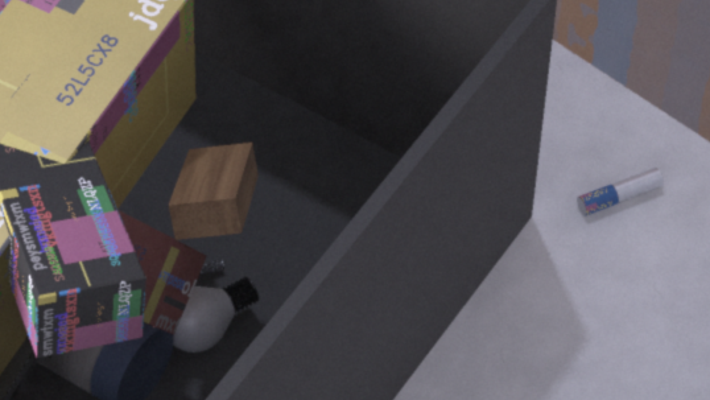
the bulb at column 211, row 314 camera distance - 104 cm
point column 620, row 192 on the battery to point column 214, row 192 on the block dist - 24 cm
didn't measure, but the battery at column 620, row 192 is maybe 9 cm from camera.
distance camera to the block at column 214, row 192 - 97 cm
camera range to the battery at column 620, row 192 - 111 cm
